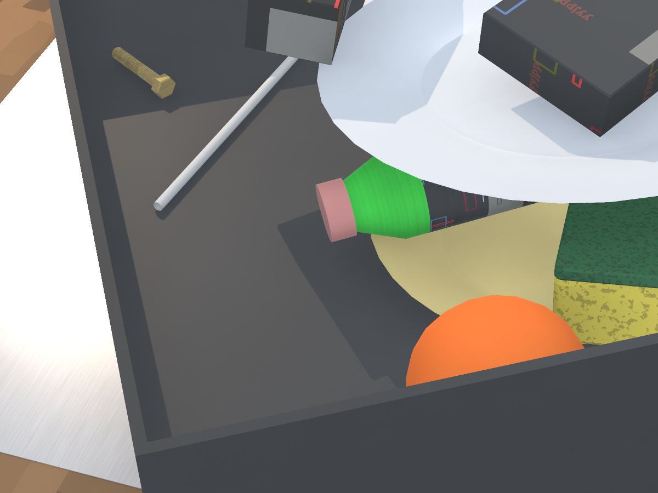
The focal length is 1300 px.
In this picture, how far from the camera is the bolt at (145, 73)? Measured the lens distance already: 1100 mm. 1100 mm
